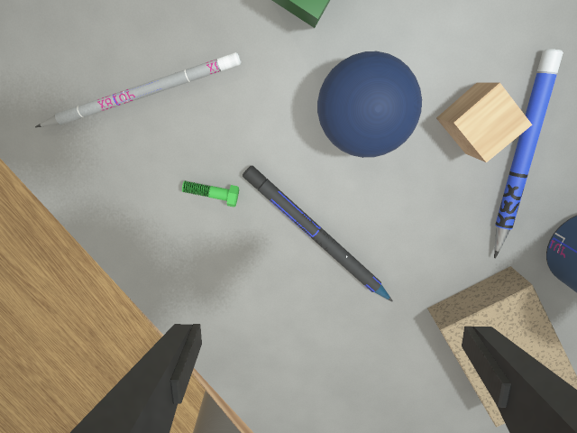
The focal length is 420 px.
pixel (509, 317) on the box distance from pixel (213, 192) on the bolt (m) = 0.207
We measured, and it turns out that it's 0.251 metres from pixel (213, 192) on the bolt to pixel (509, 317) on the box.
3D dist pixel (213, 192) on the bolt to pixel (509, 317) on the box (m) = 0.251
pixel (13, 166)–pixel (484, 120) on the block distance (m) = 0.355
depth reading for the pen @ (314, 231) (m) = 0.336
